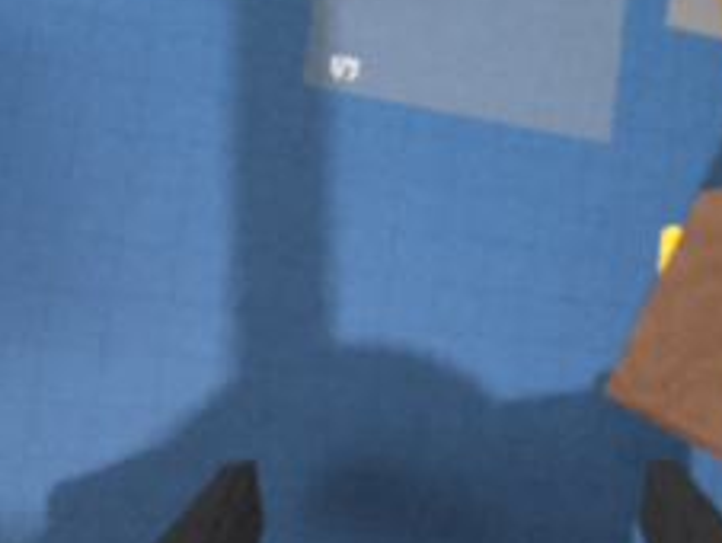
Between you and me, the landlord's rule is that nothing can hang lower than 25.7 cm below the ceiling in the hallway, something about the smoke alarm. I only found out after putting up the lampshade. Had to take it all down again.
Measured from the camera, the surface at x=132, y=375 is 14.3 cm away.
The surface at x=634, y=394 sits 14.2 cm from the camera.
